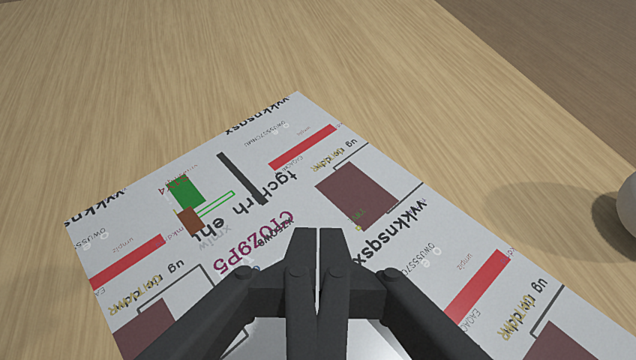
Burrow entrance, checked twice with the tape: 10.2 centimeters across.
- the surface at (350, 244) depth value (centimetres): 20.2
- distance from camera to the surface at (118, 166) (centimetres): 24.8
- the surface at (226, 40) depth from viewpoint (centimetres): 35.6
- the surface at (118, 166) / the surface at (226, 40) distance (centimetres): 19.1
